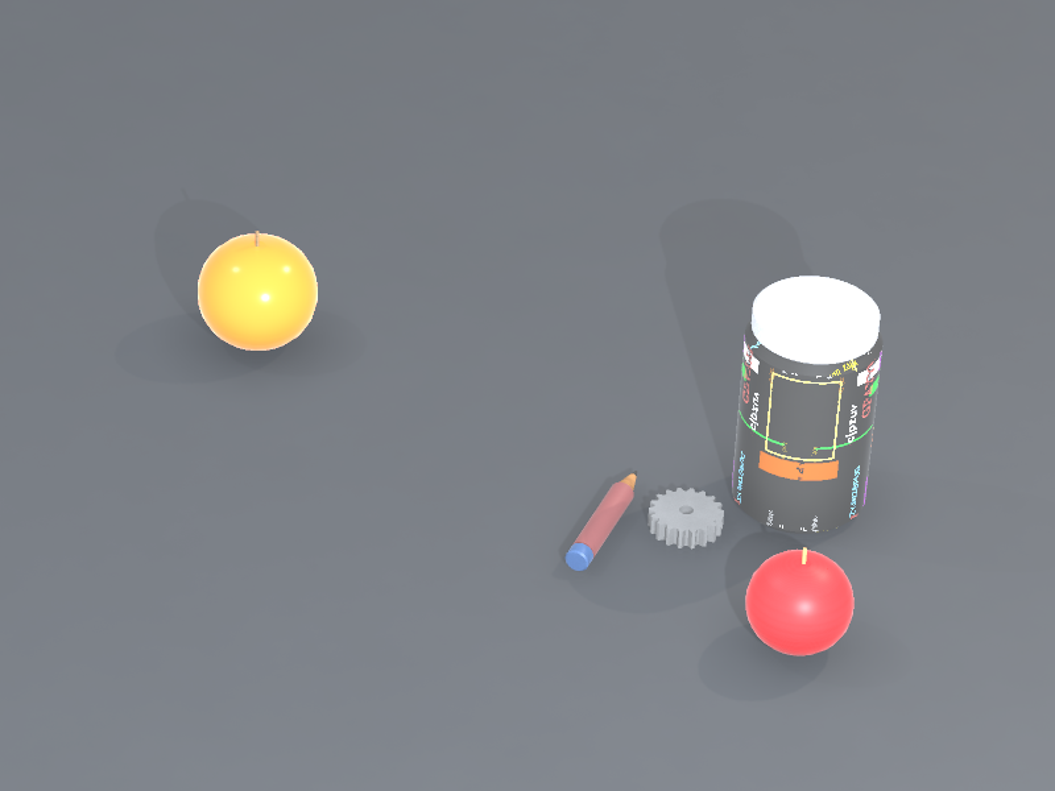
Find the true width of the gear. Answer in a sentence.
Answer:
Measured across, the gear comes to 4 centimetres.
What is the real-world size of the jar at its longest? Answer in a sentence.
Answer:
The longest visible dimension of the jar is 15 centimetres.
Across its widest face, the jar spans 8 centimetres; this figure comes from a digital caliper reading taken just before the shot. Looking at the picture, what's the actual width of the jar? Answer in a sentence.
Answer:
The width across the jar works out to 8 centimetres.
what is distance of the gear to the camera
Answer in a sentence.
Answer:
The distance from the camera to the gear is 223 centimetres.
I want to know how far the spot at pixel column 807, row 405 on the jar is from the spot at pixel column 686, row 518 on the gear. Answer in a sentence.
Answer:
A straight line from the spot at pixel column 807, row 405 on the jar to the spot at pixel column 686, row 518 on the gear would be 11 centimetres long.
